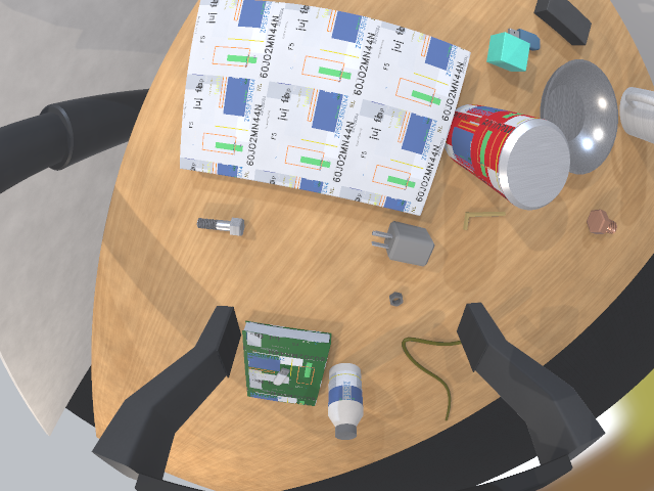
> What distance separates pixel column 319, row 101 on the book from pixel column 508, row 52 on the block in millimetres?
Approx. 184 millimetres
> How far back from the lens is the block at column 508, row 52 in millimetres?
Approx. 193 millimetres
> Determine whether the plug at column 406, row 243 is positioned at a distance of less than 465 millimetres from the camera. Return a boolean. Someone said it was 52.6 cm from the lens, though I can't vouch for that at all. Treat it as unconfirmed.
True
